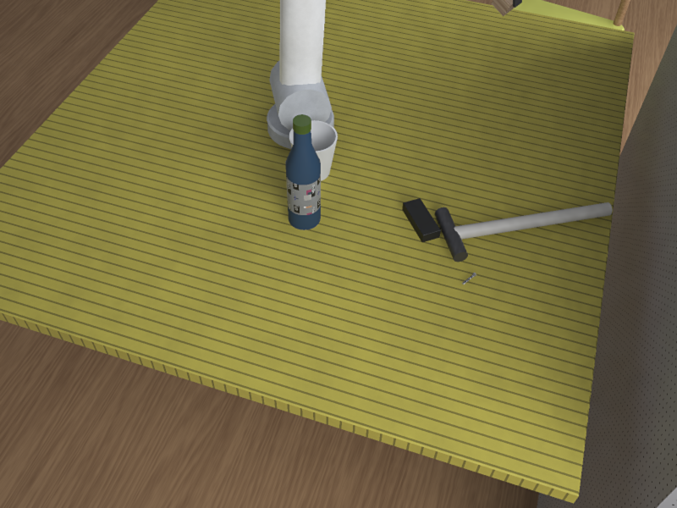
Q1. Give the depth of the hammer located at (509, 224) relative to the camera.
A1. About 1.29 metres

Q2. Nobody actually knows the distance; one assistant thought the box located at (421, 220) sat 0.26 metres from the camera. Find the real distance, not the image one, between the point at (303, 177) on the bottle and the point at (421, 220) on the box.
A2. About 0.24 metres

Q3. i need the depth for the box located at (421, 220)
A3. About 1.3 metres

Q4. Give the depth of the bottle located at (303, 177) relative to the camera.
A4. About 1.2 metres

